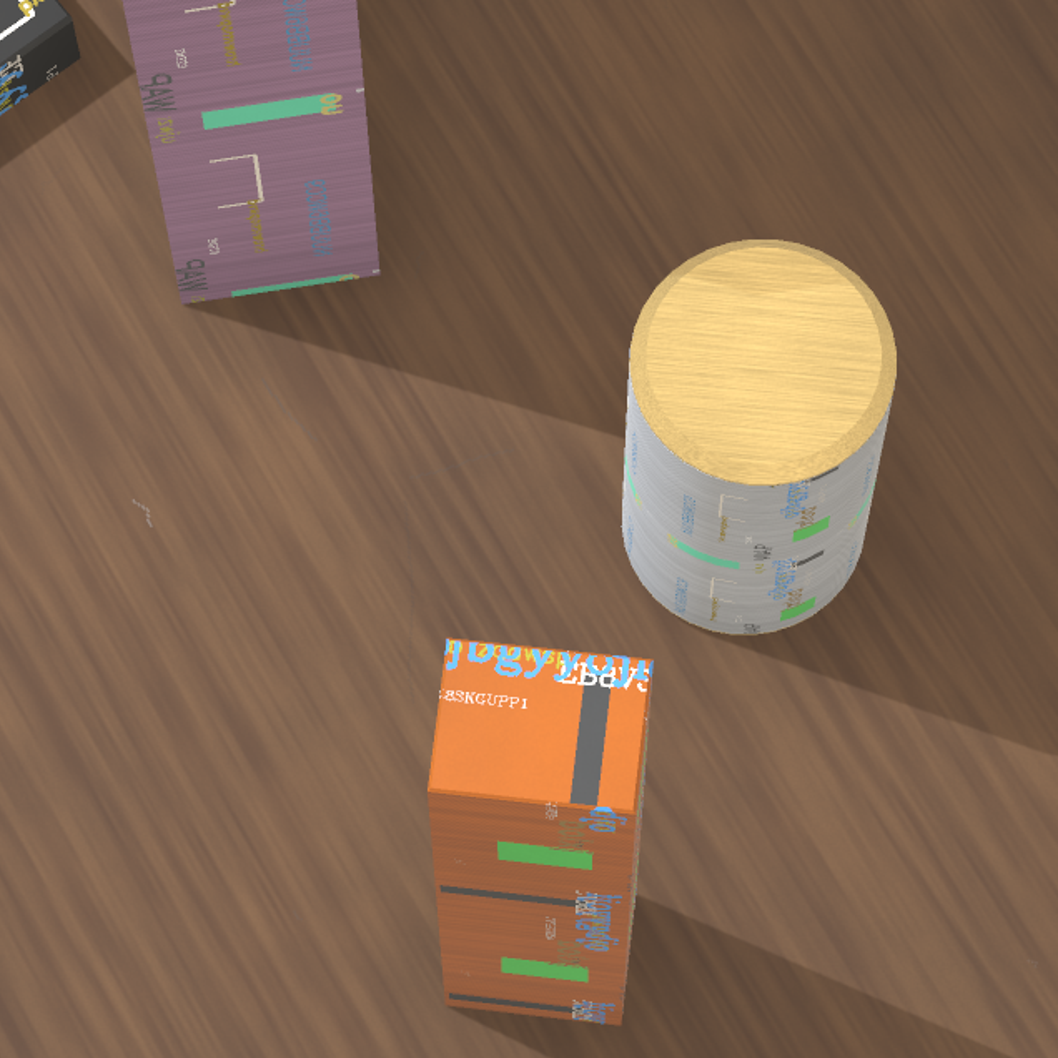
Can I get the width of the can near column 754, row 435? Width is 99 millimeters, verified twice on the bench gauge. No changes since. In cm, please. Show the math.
Physical size = 9.9 cm (your figure)
No estimate is needed, so the answer is 9.9 cm.
